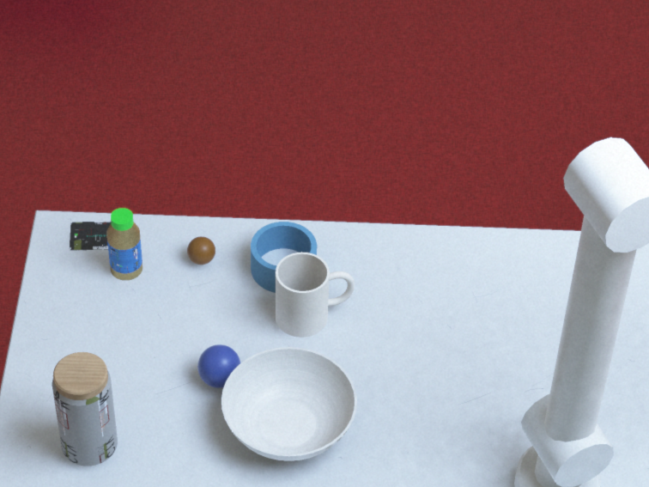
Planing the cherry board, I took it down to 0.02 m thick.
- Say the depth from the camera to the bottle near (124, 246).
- around 2.27 m
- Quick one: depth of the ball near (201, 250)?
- around 2.32 m
